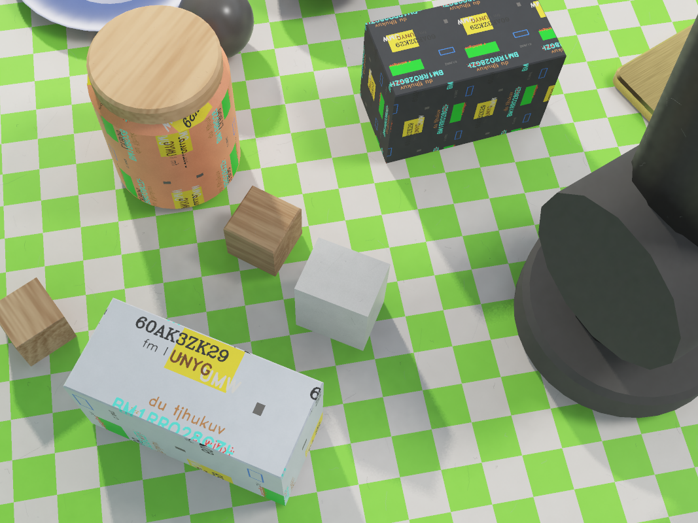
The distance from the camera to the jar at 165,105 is 540 mm.
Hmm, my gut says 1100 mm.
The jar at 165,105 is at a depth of 540 mm.
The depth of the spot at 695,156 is 405 mm.
